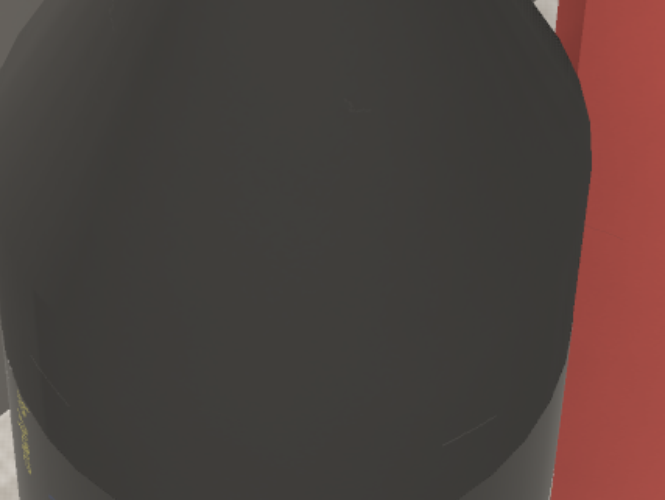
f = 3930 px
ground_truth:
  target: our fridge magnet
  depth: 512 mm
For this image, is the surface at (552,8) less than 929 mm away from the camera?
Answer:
Yes
